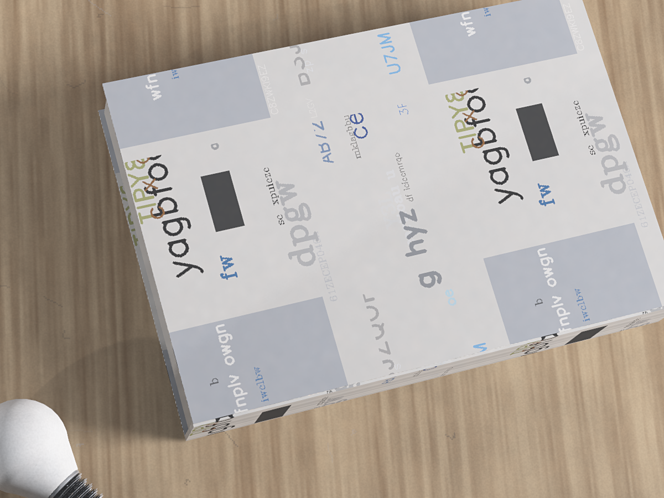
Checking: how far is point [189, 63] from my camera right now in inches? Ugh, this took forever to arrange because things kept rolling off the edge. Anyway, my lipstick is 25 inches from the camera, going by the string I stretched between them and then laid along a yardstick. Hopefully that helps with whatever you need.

28.2

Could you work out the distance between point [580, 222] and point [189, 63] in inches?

6.7

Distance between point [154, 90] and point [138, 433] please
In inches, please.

5.2

